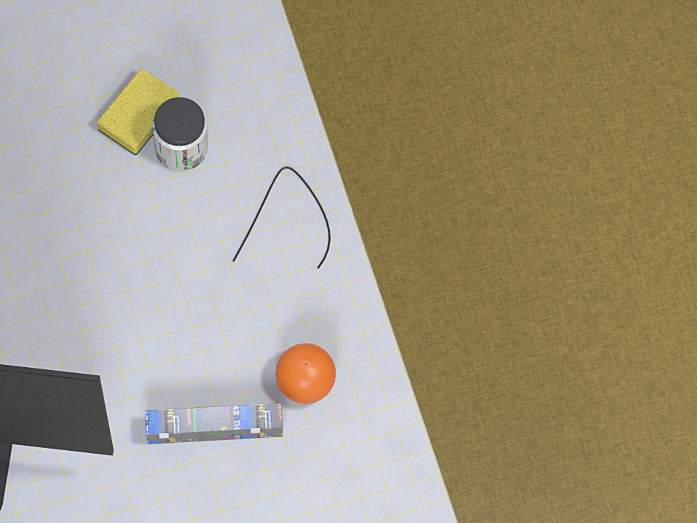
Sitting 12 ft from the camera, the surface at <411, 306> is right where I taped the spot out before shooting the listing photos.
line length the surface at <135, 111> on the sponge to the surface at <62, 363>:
1 ft
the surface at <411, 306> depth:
12 ft
